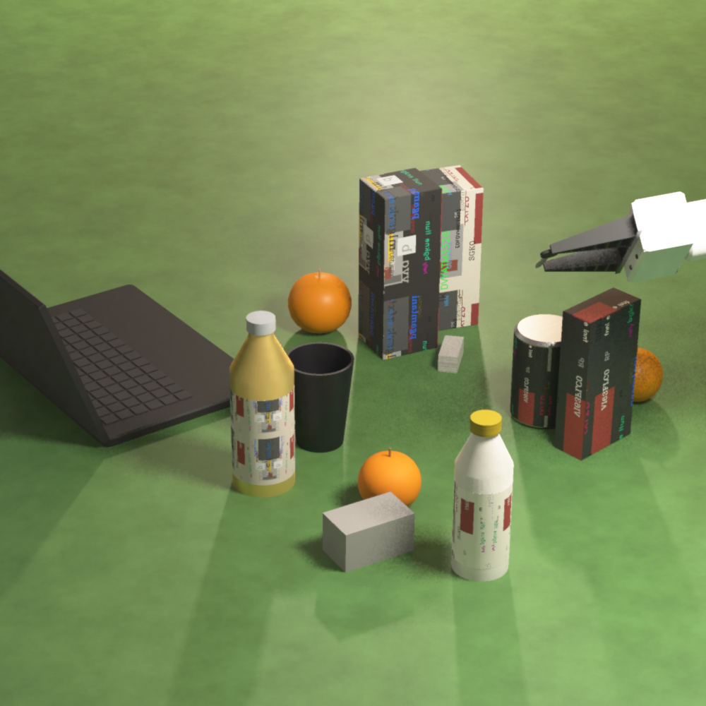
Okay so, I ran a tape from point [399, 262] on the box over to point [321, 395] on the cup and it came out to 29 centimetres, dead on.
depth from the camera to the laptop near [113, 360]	277 centimetres
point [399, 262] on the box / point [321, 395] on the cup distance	29 centimetres
